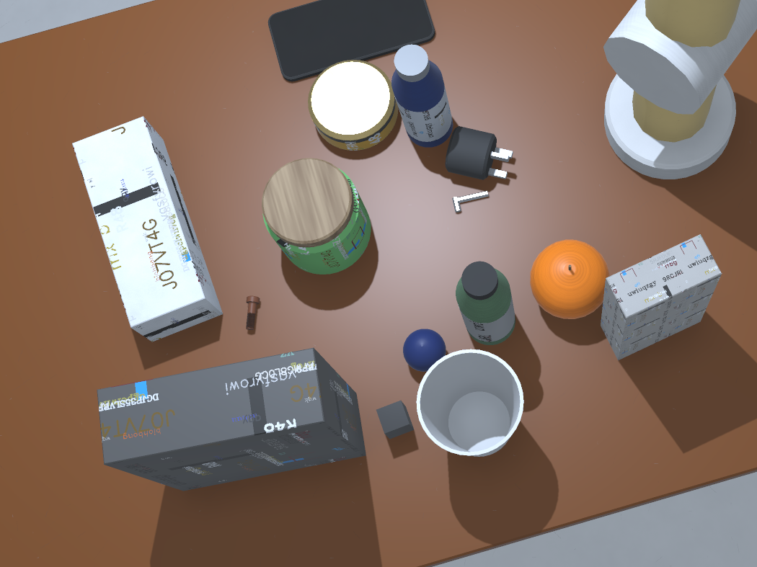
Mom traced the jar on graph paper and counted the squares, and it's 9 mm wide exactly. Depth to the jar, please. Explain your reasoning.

9 mm can't be right, so I'll go by the picture.
Physical size ≈ 8.5 cm
Endpoints: (275, 241), (356, 191)
Size in the image = √((356 − 275)² + (241 − 191)²) = 95 px
Focal length ≈ 1210 px
Distance = focal length × physical size / size in the image = 1210 × 8.5 / 95 = 108.3 cm
